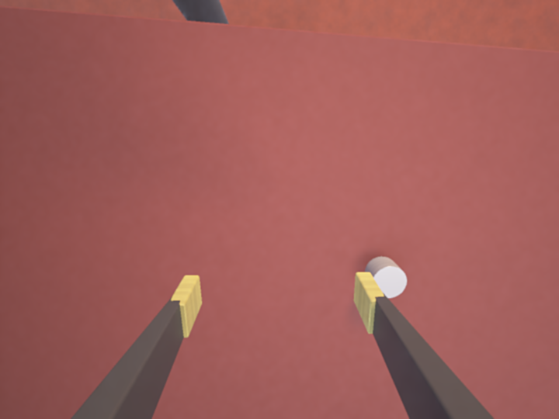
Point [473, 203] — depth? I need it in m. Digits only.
0.3
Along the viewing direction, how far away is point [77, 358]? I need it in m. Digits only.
0.33
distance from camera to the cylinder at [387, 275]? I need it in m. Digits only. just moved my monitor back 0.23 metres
0.29
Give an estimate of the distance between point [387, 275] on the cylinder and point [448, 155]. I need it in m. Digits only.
0.13
